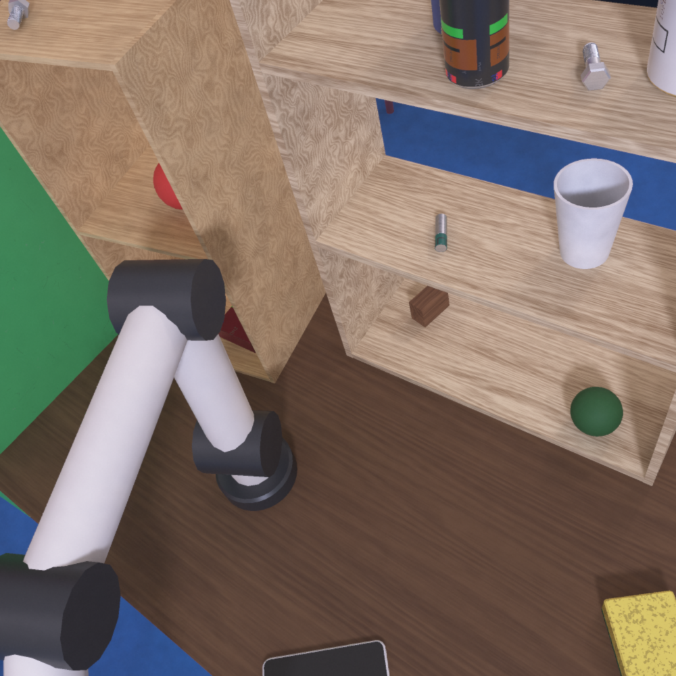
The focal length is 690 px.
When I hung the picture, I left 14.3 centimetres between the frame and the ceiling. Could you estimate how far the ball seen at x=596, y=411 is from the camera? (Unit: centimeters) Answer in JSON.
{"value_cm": 86.1}
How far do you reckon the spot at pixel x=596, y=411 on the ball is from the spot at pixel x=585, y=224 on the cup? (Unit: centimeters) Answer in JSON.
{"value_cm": 27.4}
